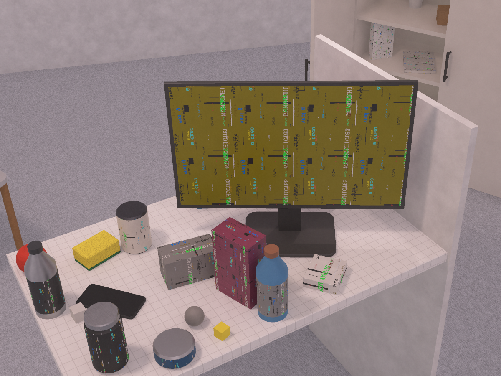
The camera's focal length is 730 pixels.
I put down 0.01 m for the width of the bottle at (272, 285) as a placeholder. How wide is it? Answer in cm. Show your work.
Depth ≈ 149.7 cm
Endpoints: (256, 283), (287, 282)
Size in pixels = √((287 - 256)² + (283 - 282)²) = 31 px
Physical size = depth · size in pixels / focal length = 149.7 · 31 / 730 = 6.4 cm
